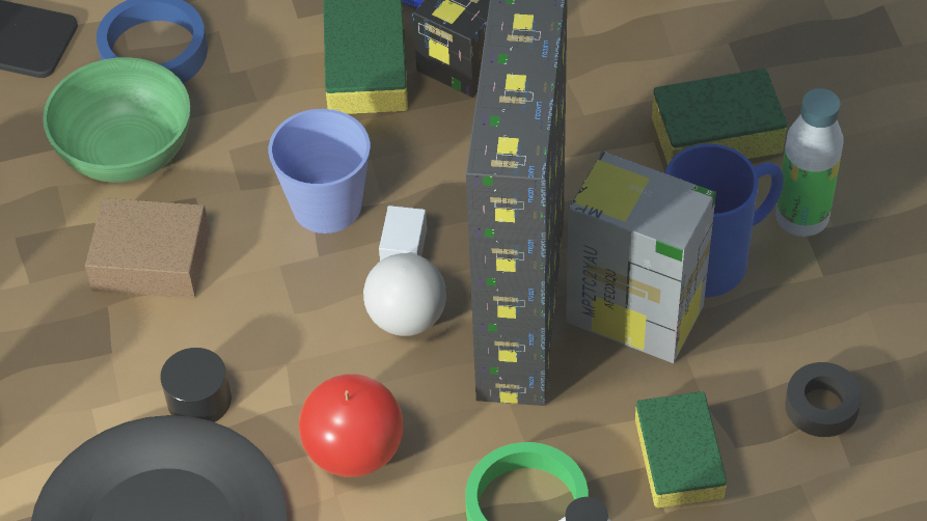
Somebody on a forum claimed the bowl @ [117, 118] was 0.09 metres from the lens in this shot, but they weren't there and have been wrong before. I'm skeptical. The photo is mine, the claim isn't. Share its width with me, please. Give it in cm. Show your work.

Distance: about 180.3 cm
Opposite edges: (44, 128), (189, 112)
Size in pixels = sqrt((189 - 44)^2 + (128 - 112)^2) = 146 px
Focal length: about 2110 px
True size = distance * size in pixels / focal length = 180.3 * 146 / 2110 = 12.5 cm
